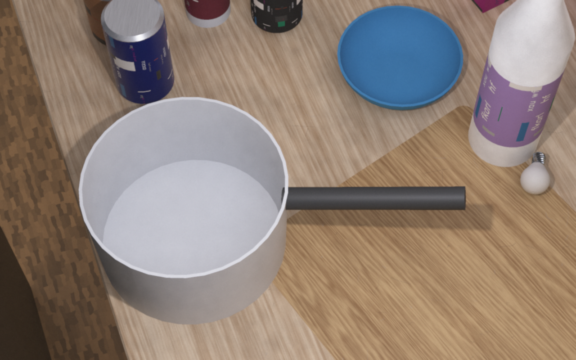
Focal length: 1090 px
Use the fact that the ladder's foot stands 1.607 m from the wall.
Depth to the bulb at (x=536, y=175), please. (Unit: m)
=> 1.142
